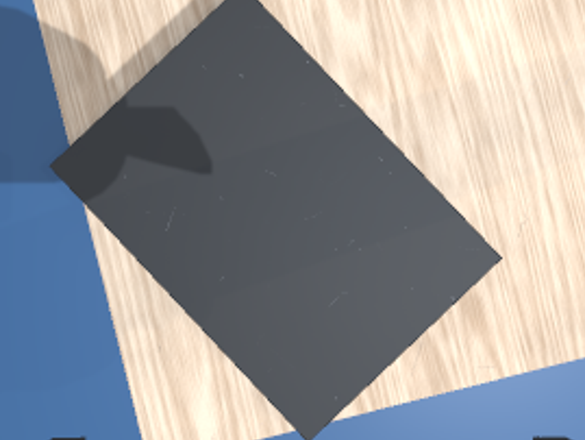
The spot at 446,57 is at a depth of 517 millimetres.
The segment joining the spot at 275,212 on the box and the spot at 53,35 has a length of 201 millimetres.
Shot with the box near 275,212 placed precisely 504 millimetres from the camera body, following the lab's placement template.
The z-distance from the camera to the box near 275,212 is 504 millimetres.
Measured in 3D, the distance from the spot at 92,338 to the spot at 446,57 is 329 millimetres.
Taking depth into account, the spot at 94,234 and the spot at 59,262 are 33 millimetres apart.
